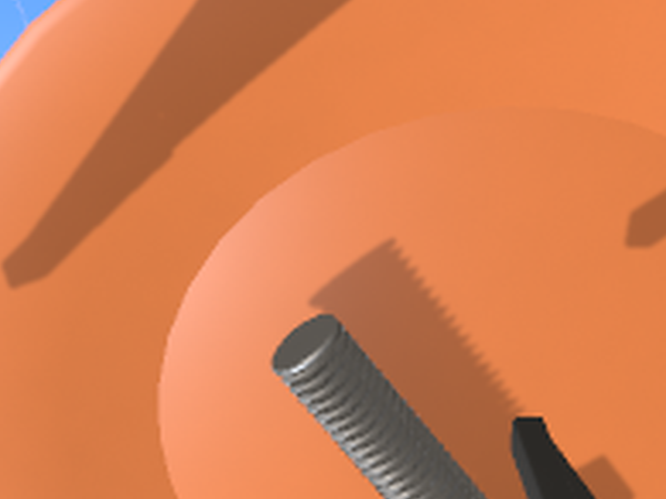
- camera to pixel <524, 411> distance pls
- 0.214 m or so.
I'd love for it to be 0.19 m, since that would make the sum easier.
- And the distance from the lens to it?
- It's about 0.214 m away.
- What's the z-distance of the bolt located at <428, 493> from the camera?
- The bolt located at <428, 493> sits about 0.2 m away.
